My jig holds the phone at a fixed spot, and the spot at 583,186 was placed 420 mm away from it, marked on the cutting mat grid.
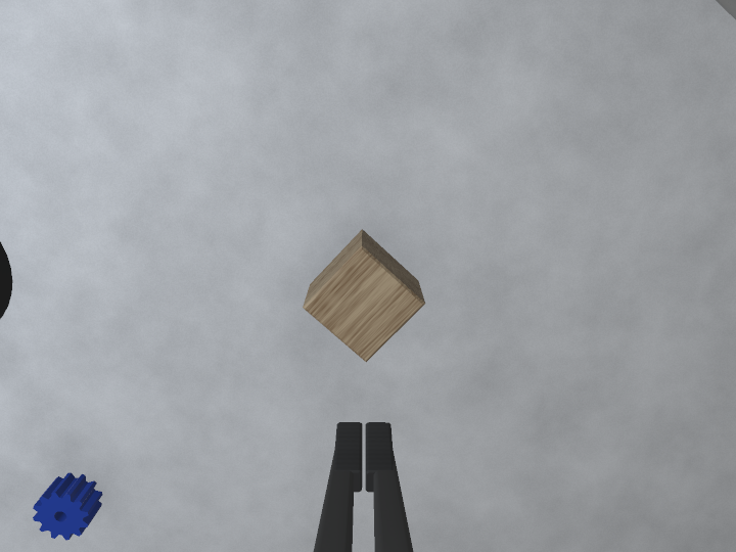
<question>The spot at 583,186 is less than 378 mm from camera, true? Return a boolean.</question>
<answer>false</answer>
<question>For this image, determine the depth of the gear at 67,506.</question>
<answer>It's 460 mm away.</answer>
